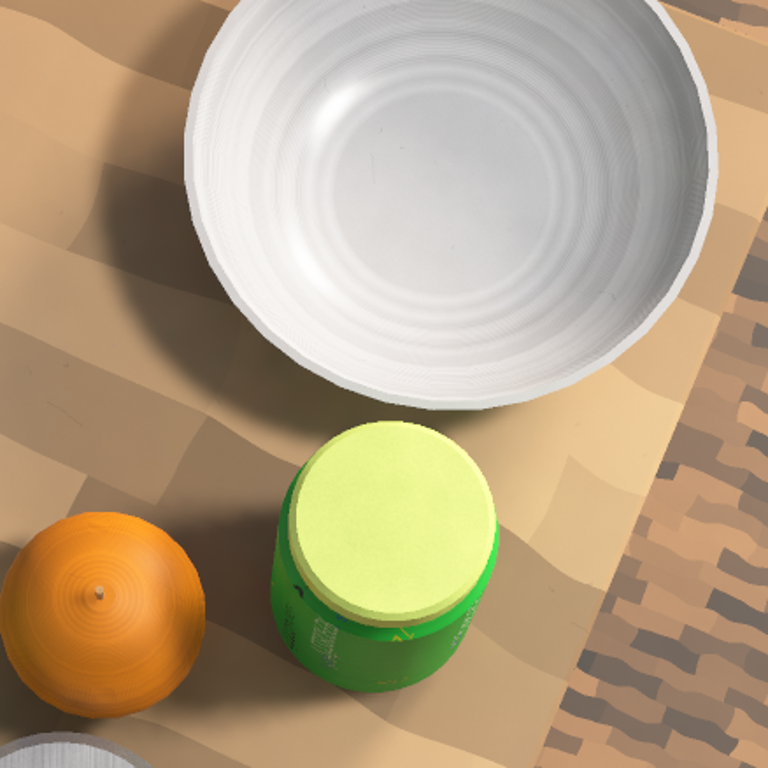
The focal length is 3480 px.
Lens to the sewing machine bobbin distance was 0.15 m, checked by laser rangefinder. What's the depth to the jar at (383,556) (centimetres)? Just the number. 101.4
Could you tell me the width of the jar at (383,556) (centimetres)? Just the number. 6.4
